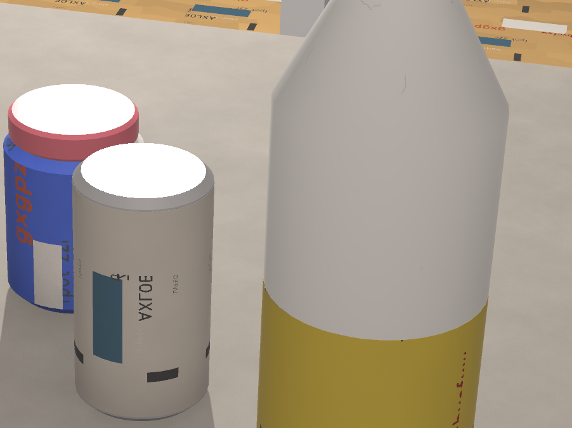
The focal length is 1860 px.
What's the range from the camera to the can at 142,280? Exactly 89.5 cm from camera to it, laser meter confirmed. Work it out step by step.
Distance from the camera ≈ 89.5 cm (as stated)
There's nothing to calculate: the depth is 89.5 cm.
